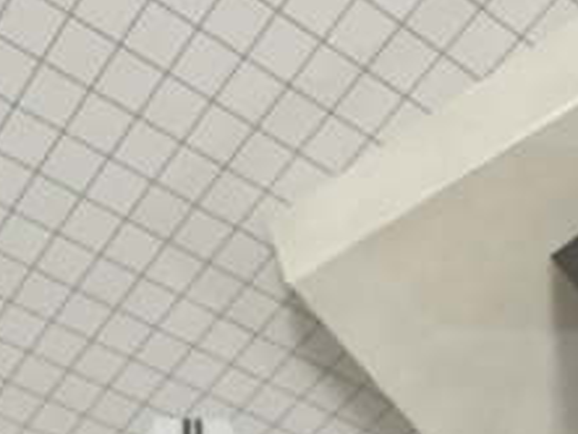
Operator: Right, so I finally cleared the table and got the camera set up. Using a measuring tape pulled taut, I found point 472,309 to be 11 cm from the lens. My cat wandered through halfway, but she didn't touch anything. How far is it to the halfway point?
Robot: That would be 5.5 cm.
